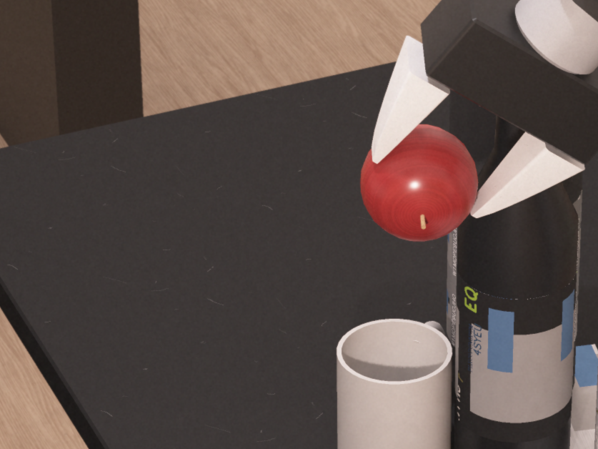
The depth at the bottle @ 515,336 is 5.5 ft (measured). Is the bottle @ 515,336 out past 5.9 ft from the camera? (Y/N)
N
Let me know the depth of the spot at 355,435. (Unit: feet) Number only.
5.6
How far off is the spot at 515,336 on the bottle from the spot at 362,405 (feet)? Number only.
0.3
